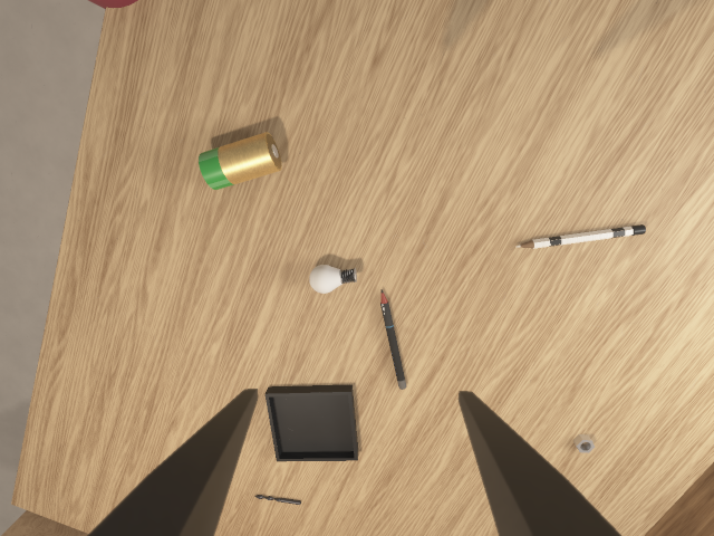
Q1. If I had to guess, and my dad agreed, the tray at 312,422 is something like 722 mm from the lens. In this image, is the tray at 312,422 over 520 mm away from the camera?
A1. No

